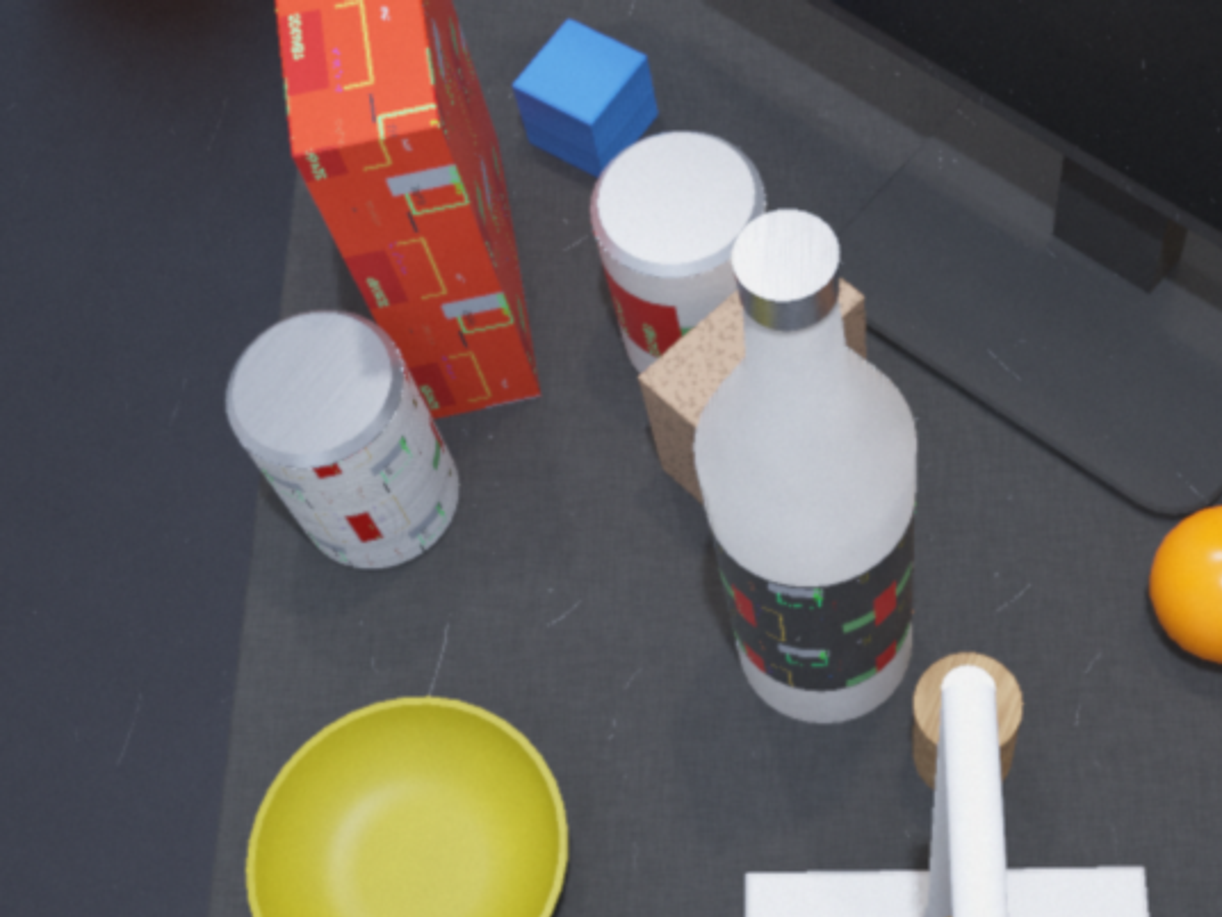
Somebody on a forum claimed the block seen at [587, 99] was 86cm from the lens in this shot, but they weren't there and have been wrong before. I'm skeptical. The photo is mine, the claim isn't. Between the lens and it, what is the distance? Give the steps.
Physical span ≈ 6.6 cm
Endpoints: (527, 68), (644, 129)
Apparent span = √((644 − 527)² + (129 − 68)²) = 132 px
Focal length ≈ 1770 px
Depth = focal length × physical span / apparent span = 1770 × 6.6 / 132 = 88.5 cm
